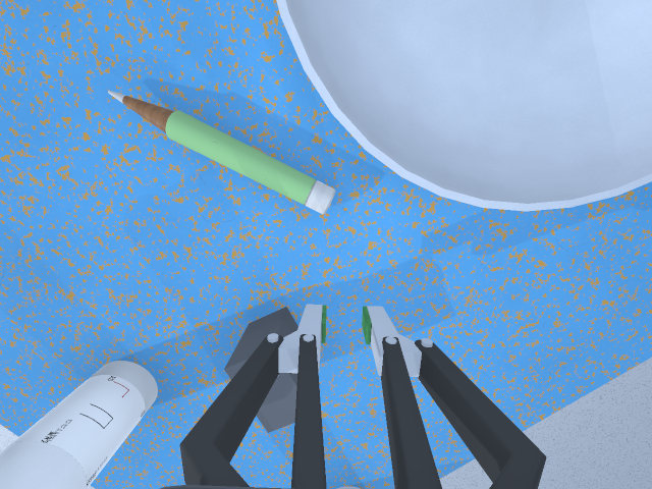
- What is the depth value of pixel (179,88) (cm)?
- Relative to the camera, pixel (179,88) sits at a depth of 15.3 cm.
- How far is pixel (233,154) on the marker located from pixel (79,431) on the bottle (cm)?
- A string stretched from pixel (233,154) on the marker to pixel (79,431) on the bottle would measure 18.2 cm.
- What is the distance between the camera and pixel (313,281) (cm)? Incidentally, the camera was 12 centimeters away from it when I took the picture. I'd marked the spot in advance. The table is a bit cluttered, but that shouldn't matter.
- Pixel (313,281) is at a depth of 12 cm.
